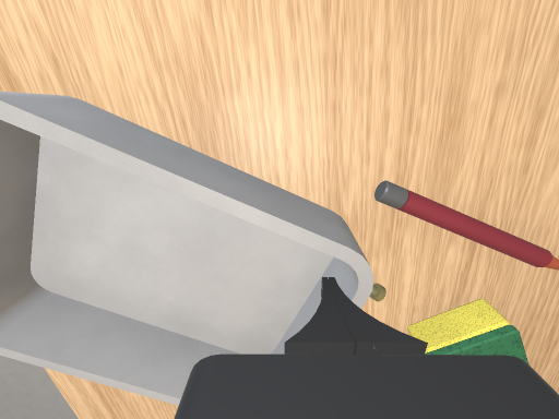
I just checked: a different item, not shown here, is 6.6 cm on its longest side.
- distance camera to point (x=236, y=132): 13.8 cm
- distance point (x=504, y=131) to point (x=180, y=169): 17.3 cm
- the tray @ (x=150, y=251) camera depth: 16.5 cm
